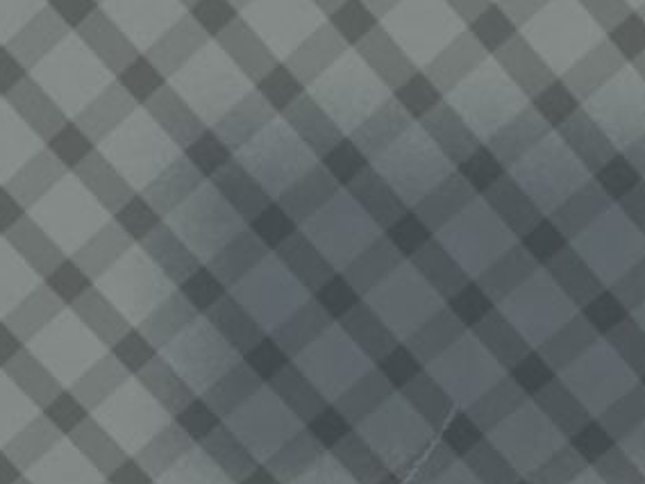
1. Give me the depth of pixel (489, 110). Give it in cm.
12.6
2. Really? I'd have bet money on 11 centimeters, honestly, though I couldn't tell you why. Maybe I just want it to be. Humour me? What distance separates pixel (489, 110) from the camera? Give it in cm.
12.6
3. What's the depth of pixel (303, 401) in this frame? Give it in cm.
12.9
